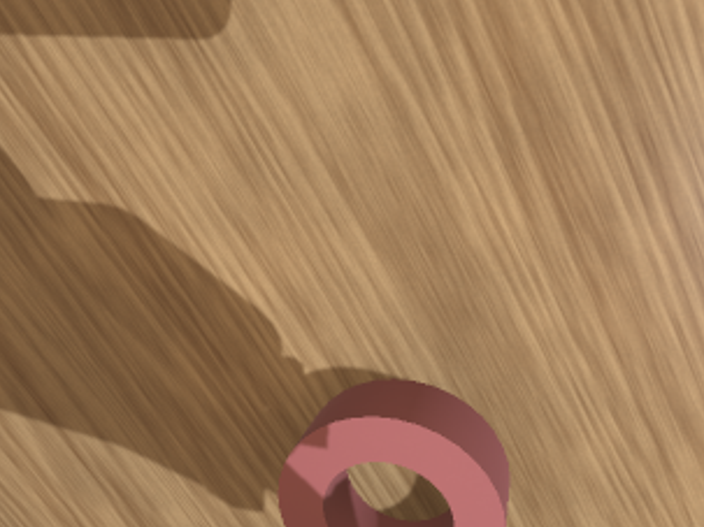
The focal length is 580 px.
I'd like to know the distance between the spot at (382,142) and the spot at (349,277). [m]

0.03

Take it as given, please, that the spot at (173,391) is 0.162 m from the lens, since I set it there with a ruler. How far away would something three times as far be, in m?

0.486

